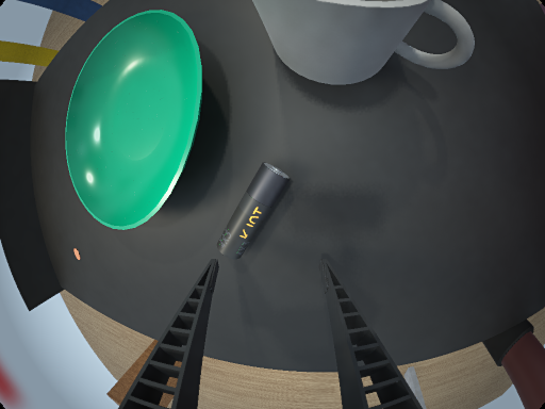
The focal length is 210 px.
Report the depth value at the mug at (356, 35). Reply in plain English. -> The camera sees the mug at (356, 35) at a depth of 6 cm.
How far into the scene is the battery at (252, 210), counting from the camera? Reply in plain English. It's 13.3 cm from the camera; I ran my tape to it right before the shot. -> The battery at (252, 210) is at a depth of 13.3 cm.
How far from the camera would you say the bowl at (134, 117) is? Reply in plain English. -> In camera coordinates, the bowl at (134, 117) has a depth of 15.5 cm.
